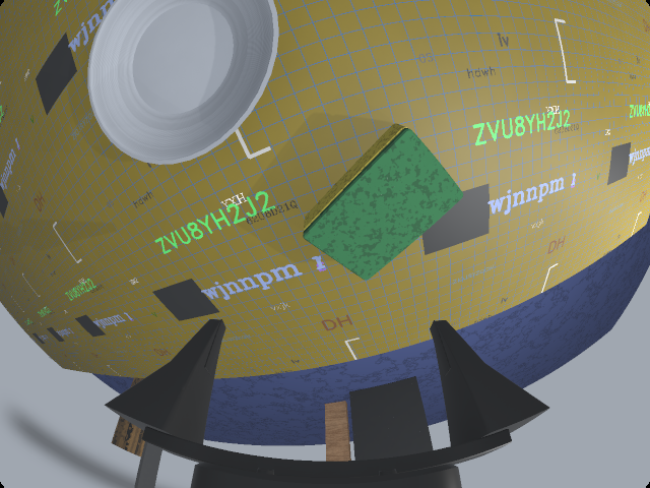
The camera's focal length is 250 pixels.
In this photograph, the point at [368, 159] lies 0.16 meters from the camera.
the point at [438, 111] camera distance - 0.16 meters
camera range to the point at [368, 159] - 0.16 meters
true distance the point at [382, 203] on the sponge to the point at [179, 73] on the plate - 0.18 meters
